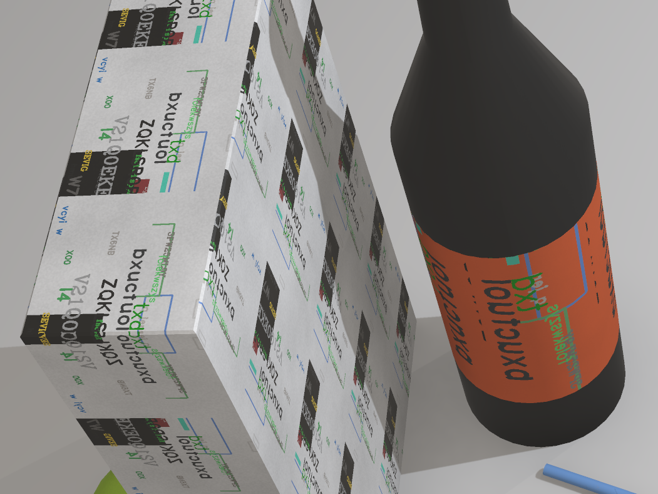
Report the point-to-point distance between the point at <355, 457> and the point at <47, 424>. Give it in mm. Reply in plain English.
211 millimetres
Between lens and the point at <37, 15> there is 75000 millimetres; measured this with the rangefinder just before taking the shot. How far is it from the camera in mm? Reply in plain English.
75000 millimetres can't be right. It looks like about 983 millimetres.
